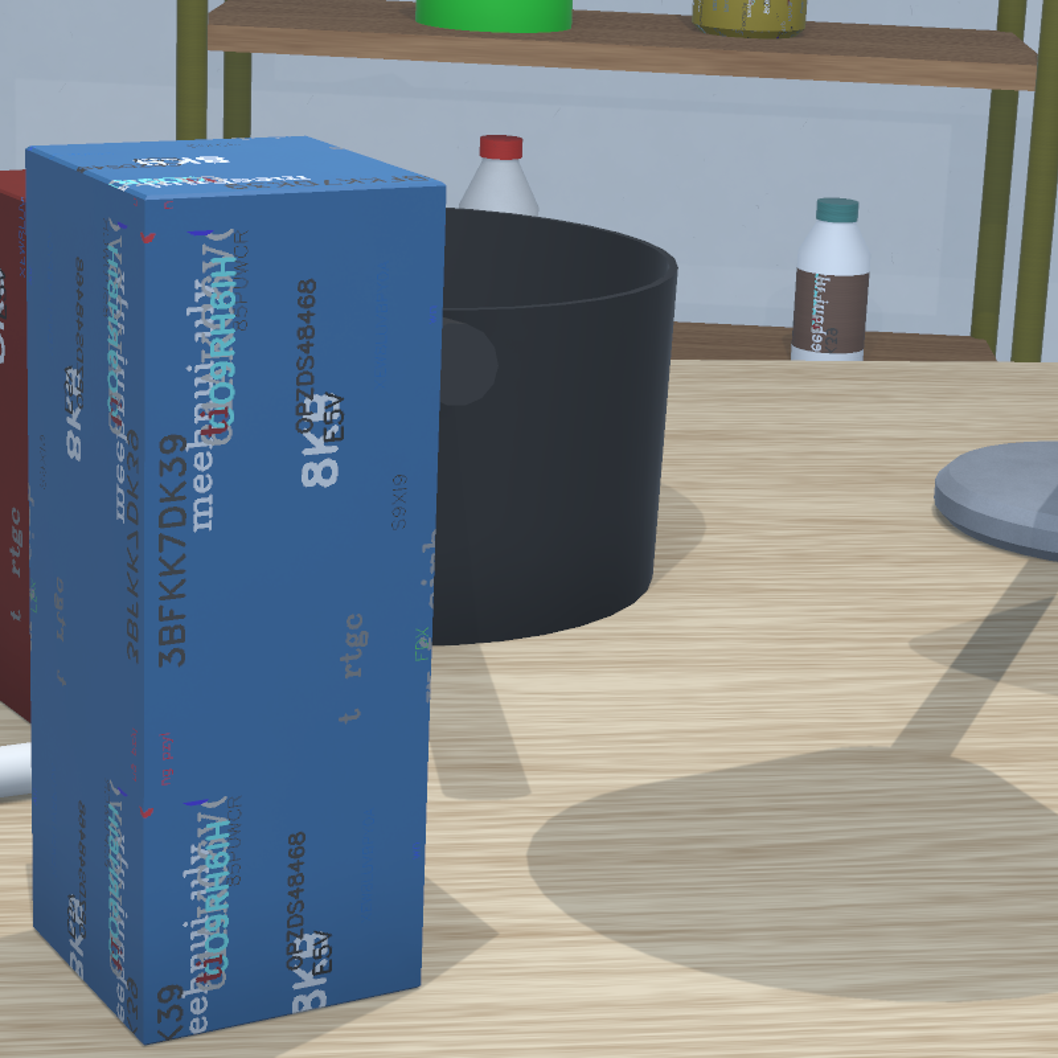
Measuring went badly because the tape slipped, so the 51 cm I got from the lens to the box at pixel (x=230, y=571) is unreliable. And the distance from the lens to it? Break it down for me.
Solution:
Physical span ≈ 20.8 cm
Opposite edges: (235, 139), (244, 1024)
Apparent span = sqrt((244 - 235)^2 + (1024 - 139)^2) = 885 px
Focal length ≈ 2790 px
Distance = focal length * physical span / apparent span = 2790 * 20.8 / 885 = 65.6 cm
